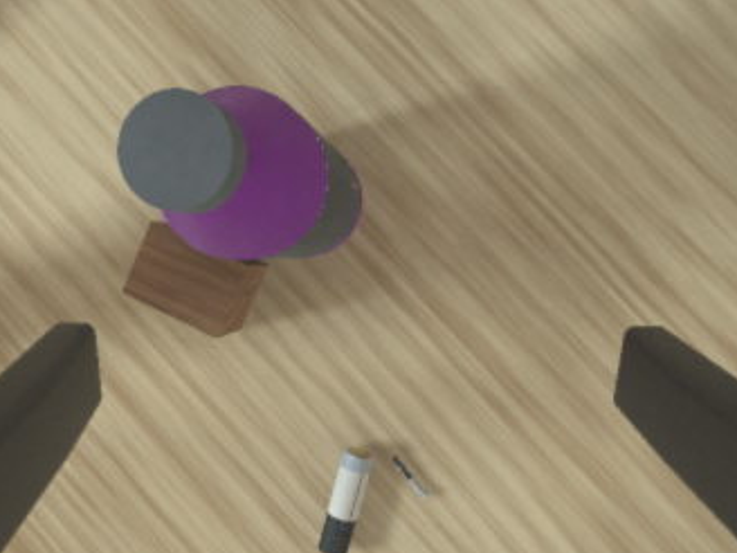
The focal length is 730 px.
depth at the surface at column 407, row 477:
342 millimetres
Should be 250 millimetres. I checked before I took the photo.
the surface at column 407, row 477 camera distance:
250 millimetres
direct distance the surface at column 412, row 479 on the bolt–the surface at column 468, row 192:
100 millimetres
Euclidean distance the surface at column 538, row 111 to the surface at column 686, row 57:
47 millimetres
